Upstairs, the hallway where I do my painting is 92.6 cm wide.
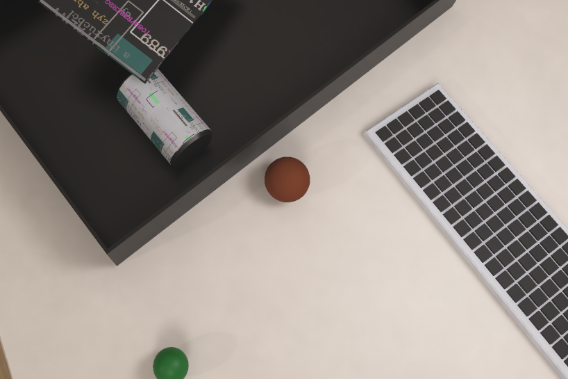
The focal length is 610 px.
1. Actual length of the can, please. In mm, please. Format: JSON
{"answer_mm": 131}
